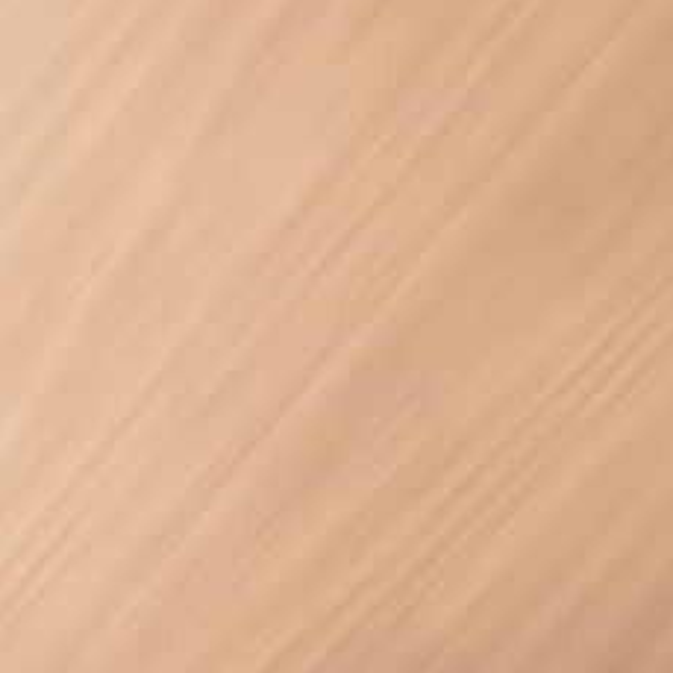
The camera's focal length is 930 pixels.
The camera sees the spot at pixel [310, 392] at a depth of 18.4 cm.
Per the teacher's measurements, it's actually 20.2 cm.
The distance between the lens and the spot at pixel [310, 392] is 20.2 cm.
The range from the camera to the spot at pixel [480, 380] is 20 cm.
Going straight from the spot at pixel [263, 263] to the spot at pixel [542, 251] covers 5.9 cm.
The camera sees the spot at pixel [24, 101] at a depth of 20.9 cm.
